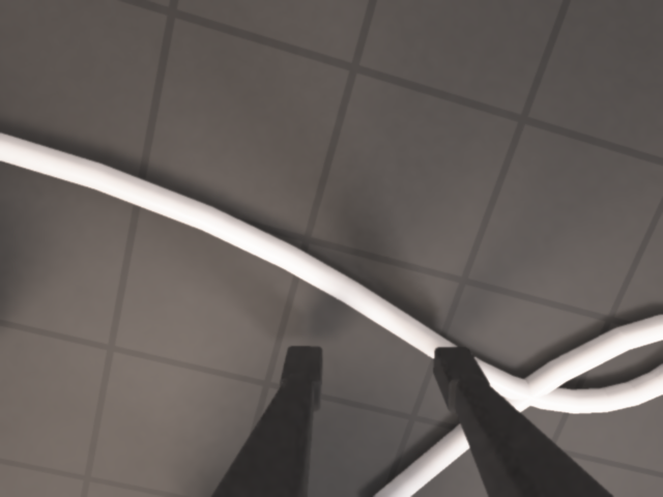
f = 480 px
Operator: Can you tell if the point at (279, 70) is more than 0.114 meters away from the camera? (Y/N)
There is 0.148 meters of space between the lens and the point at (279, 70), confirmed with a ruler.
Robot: Y
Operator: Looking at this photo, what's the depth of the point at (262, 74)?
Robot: 0.148 meters
